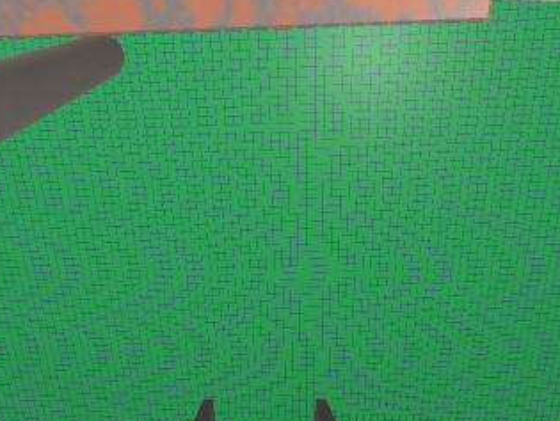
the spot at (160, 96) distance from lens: 1.154 m
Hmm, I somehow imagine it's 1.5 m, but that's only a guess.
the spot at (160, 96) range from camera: 1.154 m
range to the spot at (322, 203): 1.253 m
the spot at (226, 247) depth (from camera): 1.288 m
